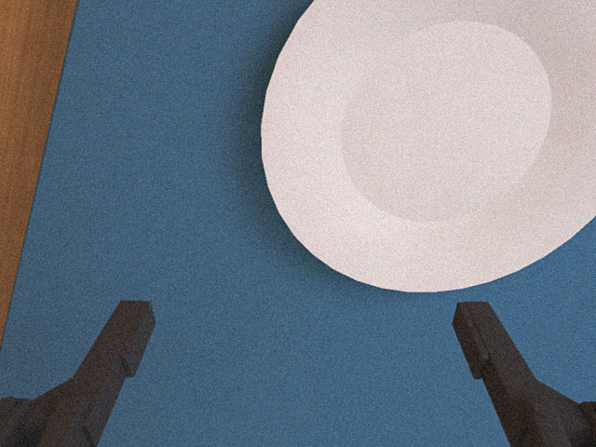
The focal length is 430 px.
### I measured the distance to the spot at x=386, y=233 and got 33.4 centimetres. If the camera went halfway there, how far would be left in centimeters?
16.7 centimetres

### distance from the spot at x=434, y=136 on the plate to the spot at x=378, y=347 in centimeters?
Around 21.6 centimetres

